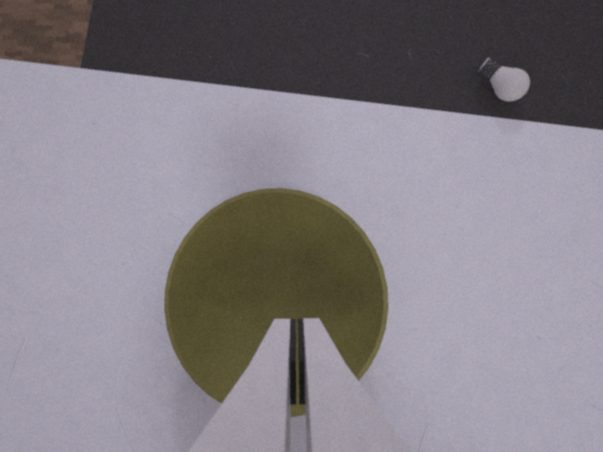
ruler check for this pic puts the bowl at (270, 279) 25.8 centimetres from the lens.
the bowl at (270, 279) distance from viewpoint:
25.8 centimetres
